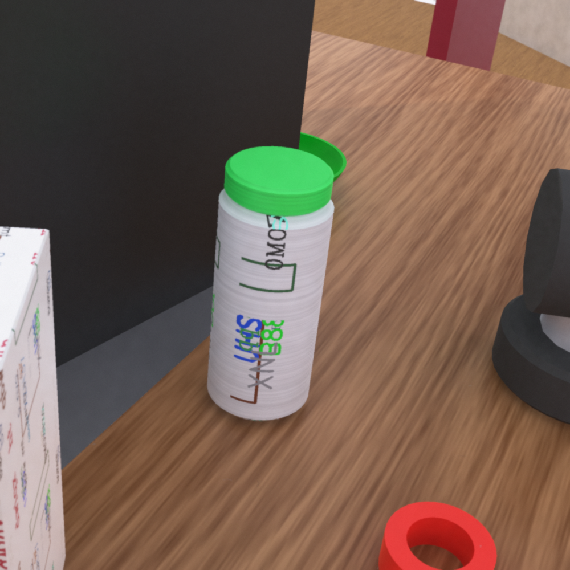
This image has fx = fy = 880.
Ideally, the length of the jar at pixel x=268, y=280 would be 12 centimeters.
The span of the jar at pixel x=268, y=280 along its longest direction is 15.2 centimeters.
